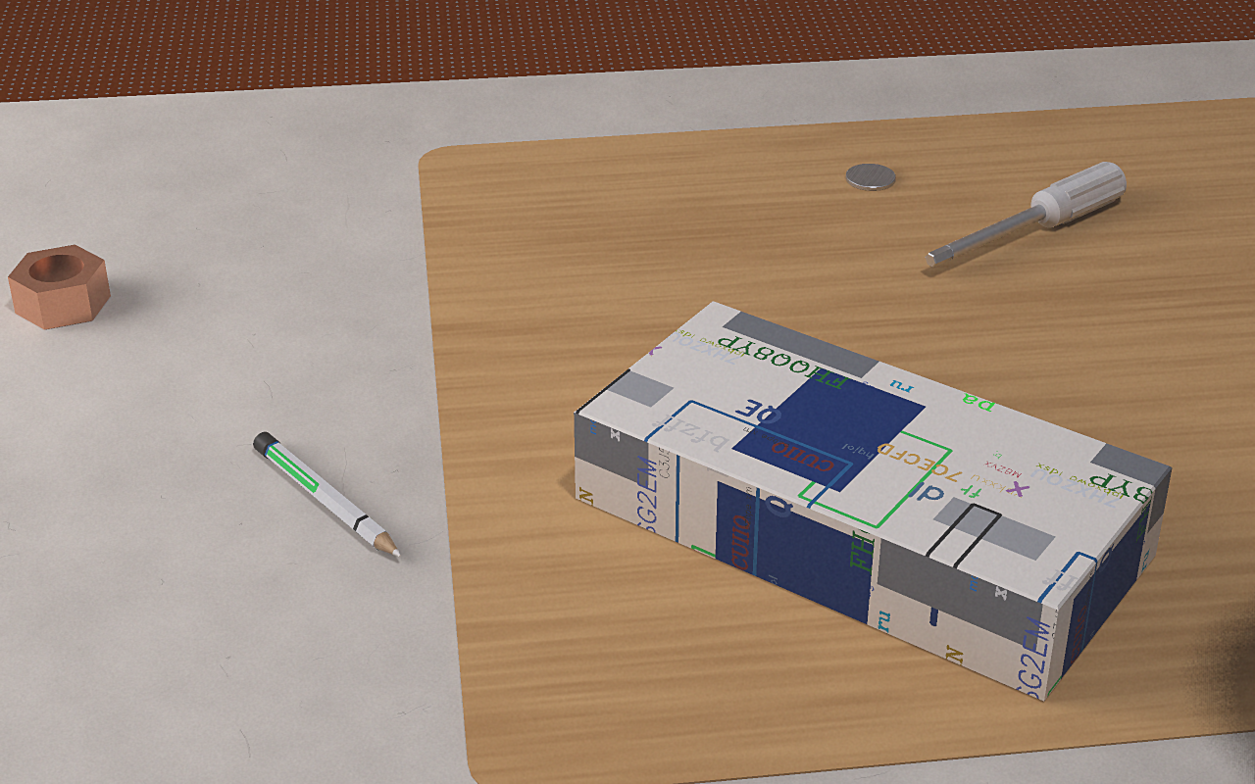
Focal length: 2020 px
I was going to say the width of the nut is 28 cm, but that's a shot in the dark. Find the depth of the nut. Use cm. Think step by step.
Actual size ≈ 3.6 cm
Opposite edges: (12, 295), (107, 278)
Size in the image = sqrt((107 - 12)^2 + (295 - 278)^2) = 97 px
Depth = focal length * actual size / size in the image = 2020 * 3.6 / 97 = 75.0 cm
